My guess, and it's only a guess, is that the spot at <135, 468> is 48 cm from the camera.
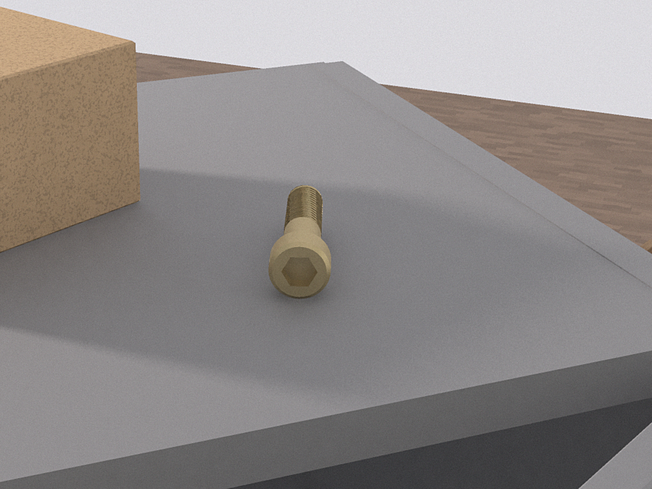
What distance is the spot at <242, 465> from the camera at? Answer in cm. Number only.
42.6
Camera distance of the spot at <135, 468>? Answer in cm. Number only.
41.3
